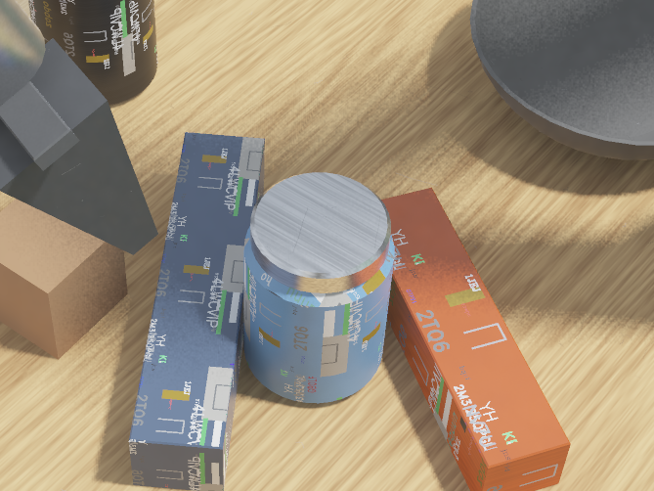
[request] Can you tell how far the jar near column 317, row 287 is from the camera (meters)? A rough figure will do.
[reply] The depth is 0.73m.
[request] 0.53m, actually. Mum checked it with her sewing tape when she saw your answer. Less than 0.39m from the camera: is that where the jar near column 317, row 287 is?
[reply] No.
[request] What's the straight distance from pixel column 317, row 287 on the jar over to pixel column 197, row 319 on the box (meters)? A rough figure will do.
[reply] 0.06m
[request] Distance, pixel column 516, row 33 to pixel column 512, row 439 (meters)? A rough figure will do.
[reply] It comes to 0.23m.
